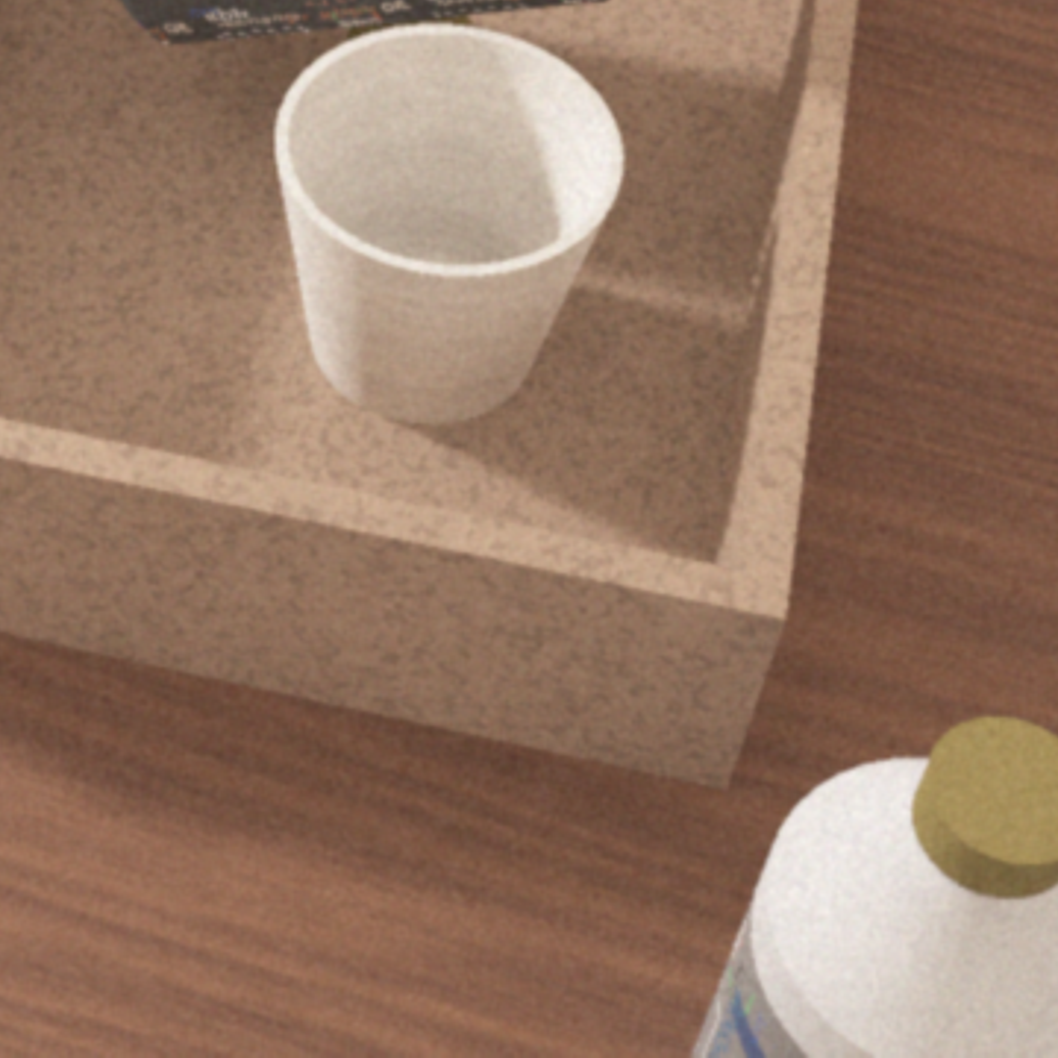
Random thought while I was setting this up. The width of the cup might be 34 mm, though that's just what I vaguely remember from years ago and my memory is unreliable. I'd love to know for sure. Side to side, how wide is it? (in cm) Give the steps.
Depth ≈ 67.5 cm
Opposite edges: (277, 141), (569, 287)
Size in the image = √((569 − 277)² + (287 − 141)²) = 326 px
Focal length ≈ 2630 px
Actual size = depth × size in the image ÷ focal length = 67.5 × 326 ÷ 2630 = 8.4 cm
